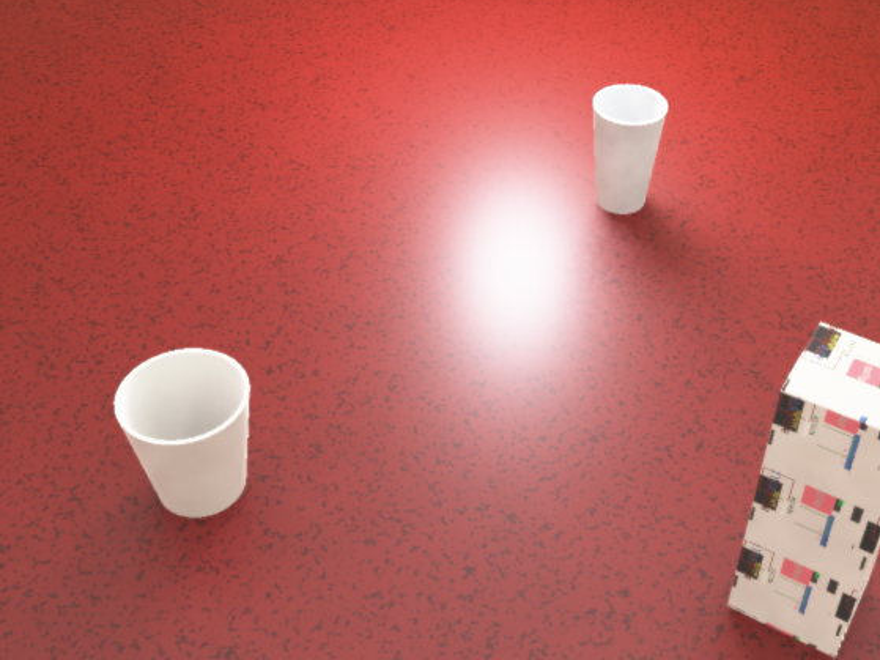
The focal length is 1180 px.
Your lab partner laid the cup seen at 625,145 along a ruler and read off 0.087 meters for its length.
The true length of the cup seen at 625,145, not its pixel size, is 0.087 meters.
